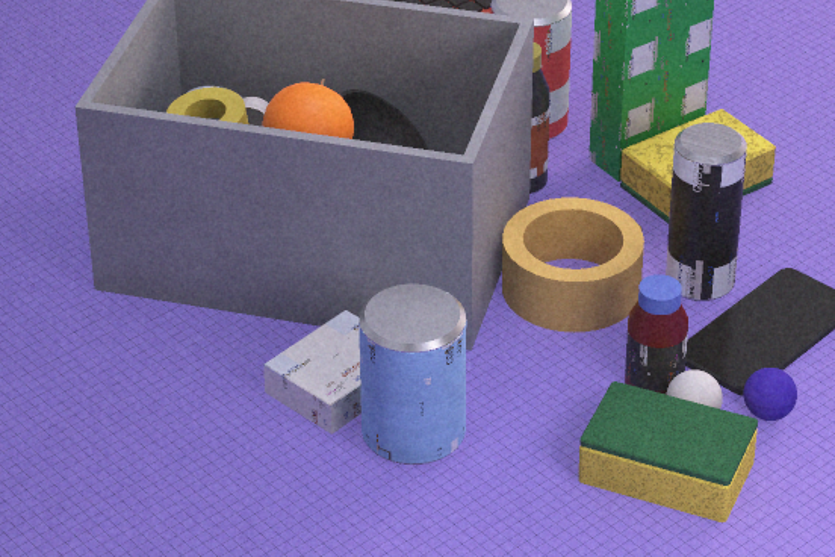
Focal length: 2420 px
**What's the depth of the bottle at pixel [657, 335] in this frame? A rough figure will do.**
Approx. 1.7 m.

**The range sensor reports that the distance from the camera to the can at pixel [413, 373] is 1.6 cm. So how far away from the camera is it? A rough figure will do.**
I think there's been a mix-up: it looks like 1.6 m, not 1.6 cm.

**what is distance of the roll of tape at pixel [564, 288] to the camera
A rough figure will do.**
Approx. 1.8 m.

